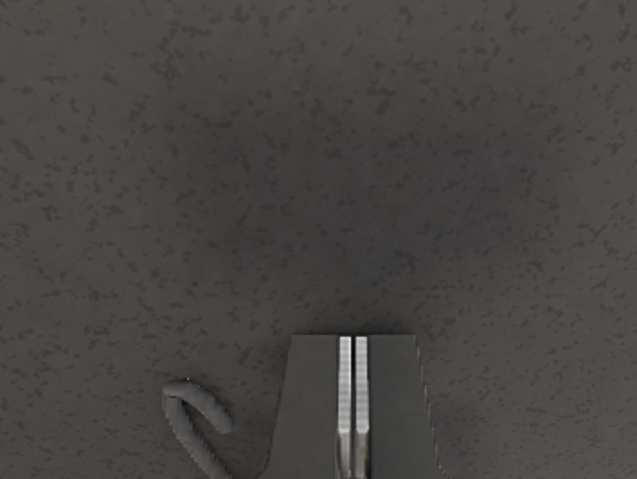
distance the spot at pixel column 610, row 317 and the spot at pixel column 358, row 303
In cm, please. The direct distance between the spot at pixel column 610, row 317 and the spot at pixel column 358, row 303 works out to 5.5 cm.
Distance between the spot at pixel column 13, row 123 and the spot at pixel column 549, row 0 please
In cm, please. The straight-line distance between the spot at pixel column 13, row 123 and the spot at pixel column 549, row 0 is 7.5 cm.
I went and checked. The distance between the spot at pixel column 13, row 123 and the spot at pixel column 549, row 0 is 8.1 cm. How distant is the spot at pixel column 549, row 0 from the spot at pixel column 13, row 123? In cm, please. Between the spot at pixel column 13, row 123 and the spot at pixel column 549, row 0, the distance is 8.1 cm.
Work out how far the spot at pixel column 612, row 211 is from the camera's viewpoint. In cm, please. The depth at the spot at pixel column 612, row 211 is 11.6 cm.
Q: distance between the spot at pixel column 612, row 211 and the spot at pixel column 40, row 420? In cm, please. As the crow flies, the spot at pixel column 612, row 211 to the spot at pixel column 40, row 420 is 12.9 cm.
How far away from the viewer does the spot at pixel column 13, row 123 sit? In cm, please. Along the camera's viewing axis, the spot at pixel column 13, row 123 is 9.3 cm out.
